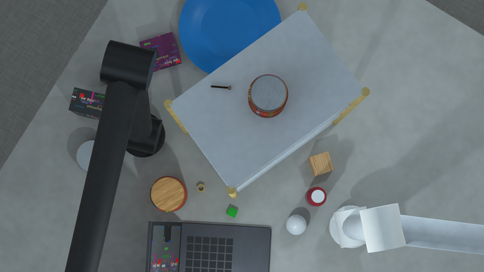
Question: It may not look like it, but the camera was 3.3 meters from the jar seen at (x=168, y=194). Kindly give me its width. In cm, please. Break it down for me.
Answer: Depth ≈ 330.0 cm (given)
Opposite edges: (149, 193), (187, 193)
Apparent span = 187 − 149 = 38 px
Focal length ≈ 1160 px
Actual span = depth × apparent span / focal length = 330.0 × 38 / 1160 = 10.8 cm
